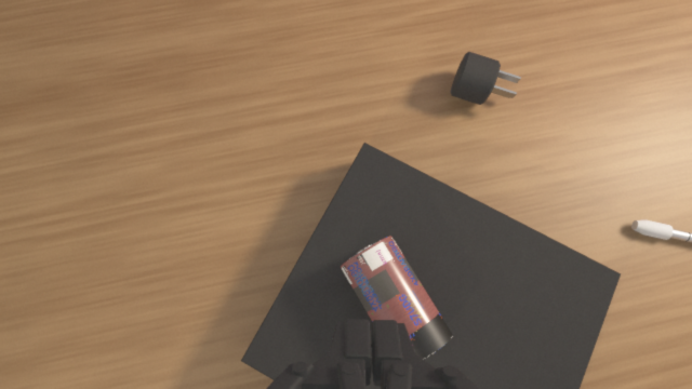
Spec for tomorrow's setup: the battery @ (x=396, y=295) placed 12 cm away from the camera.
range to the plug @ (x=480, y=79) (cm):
29
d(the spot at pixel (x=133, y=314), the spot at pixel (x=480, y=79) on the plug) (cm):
27.7
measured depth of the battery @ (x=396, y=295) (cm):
21.4
